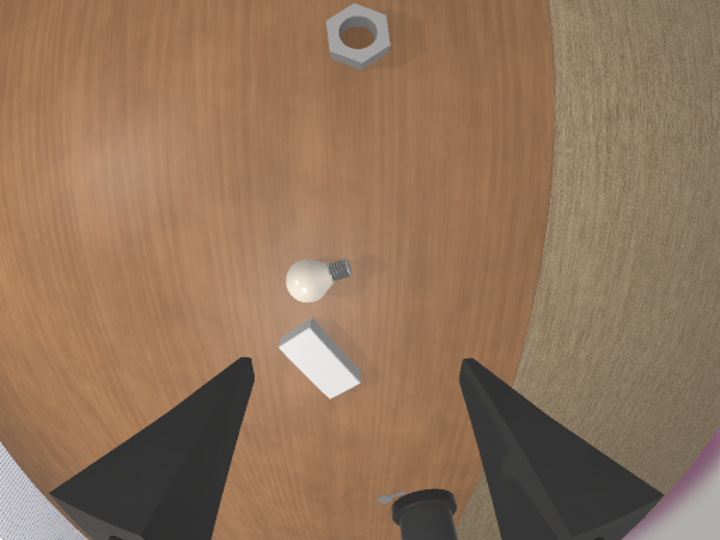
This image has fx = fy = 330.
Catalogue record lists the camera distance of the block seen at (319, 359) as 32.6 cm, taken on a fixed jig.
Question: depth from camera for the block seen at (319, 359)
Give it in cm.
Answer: 32.6 cm.

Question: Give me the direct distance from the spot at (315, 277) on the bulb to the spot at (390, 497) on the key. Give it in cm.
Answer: Approx. 41.2 cm.

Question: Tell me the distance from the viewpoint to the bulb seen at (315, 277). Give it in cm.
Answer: Approx. 28.2 cm.

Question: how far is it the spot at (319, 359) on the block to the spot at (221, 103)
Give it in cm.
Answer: Approx. 26.4 cm.

